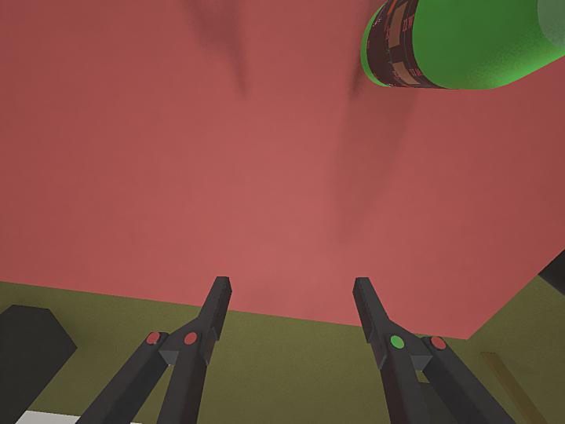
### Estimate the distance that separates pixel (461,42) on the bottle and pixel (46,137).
Approximately 28.7 centimetres

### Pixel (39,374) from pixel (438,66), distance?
Approximately 286.2 centimetres

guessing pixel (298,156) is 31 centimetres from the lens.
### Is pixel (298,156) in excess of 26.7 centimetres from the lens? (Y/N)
N

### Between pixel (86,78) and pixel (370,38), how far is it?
Approximately 20.2 centimetres

